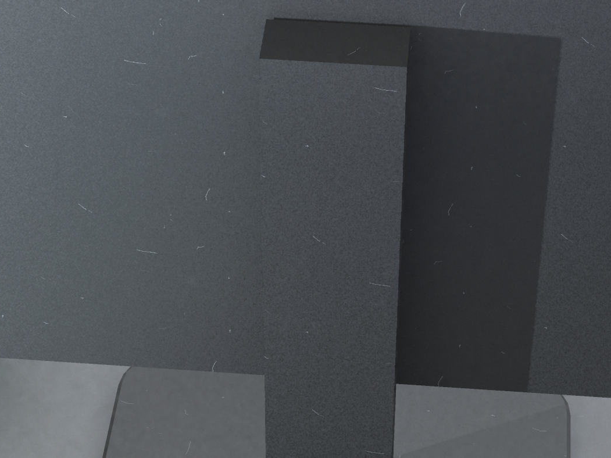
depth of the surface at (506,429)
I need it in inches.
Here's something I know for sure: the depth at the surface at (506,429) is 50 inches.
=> 50
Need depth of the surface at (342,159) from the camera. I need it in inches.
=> 40
